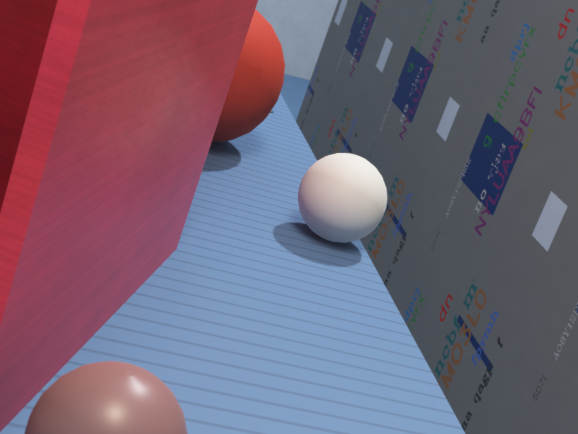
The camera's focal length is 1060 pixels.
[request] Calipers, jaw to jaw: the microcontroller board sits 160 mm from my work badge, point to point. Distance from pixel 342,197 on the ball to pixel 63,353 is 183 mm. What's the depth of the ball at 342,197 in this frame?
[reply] 451 mm.
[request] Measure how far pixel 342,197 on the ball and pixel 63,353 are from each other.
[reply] 183 mm.
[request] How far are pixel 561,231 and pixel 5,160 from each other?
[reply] 589 mm.
